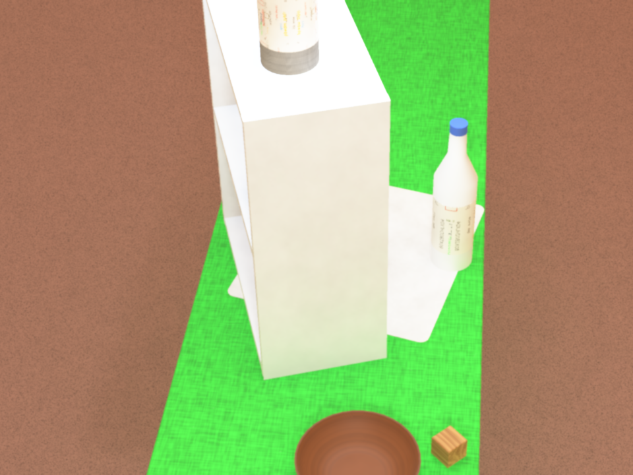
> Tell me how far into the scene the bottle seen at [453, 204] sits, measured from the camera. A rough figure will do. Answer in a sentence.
Its depth is about 216 centimetres.
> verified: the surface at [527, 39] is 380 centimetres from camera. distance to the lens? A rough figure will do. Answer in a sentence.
The camera is 380 centimetres from the surface at [527, 39].
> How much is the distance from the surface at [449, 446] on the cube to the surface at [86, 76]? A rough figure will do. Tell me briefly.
226 centimetres
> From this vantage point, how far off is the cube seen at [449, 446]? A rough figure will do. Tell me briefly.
175 centimetres.
